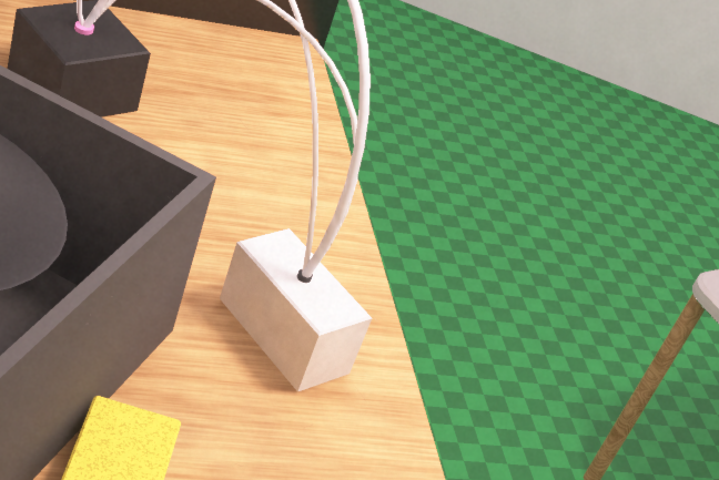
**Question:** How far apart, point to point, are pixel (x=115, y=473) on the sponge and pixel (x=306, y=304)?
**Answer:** 0.232 metres

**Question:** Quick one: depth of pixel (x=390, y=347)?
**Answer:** 1.196 metres

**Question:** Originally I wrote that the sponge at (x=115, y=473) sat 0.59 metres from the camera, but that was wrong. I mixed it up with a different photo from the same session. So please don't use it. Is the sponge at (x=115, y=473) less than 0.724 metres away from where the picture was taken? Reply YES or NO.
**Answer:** NO

